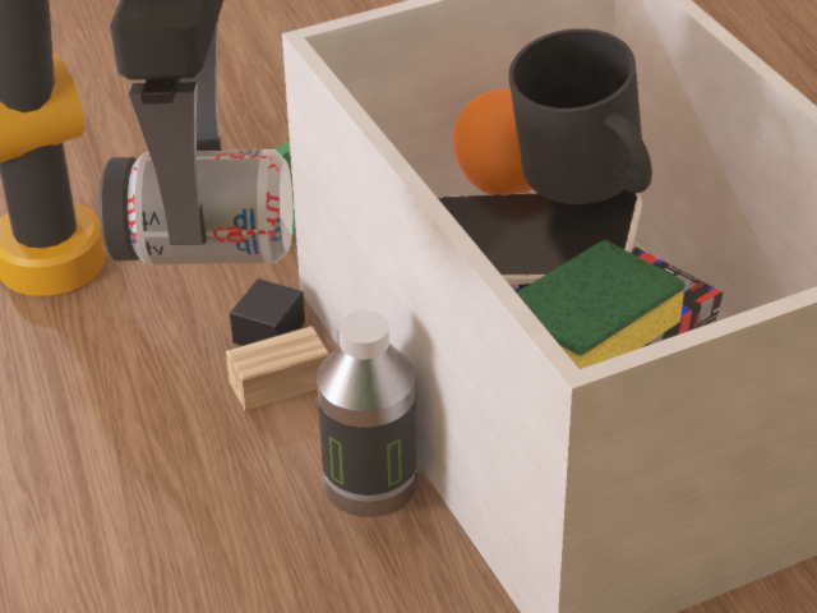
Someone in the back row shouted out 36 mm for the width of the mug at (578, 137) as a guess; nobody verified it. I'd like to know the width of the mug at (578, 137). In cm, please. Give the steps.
Depth ≈ 111.7 cm
Endpoints: (515, 126), (639, 106)
Apparent size = √((639 − 515)² + (126 − 106)²) = 126 px
Focal length ≈ 1780 px
Physical size = depth × apparent size ÷ focal length = 111.7 × 126 ÷ 1780 = 7.9 cm
